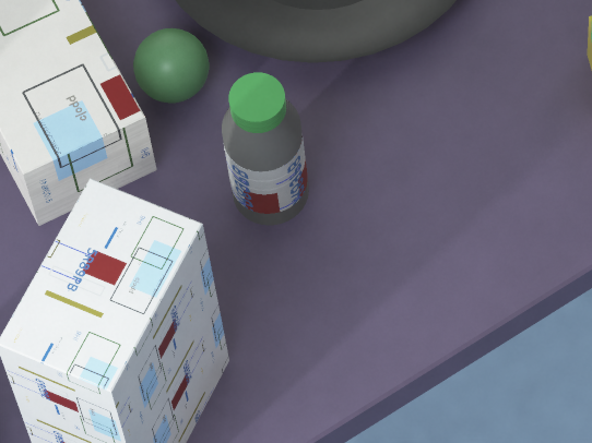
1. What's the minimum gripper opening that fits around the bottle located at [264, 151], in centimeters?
4 cm
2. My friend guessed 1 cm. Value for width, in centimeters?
4 cm
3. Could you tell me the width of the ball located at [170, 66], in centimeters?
4 cm
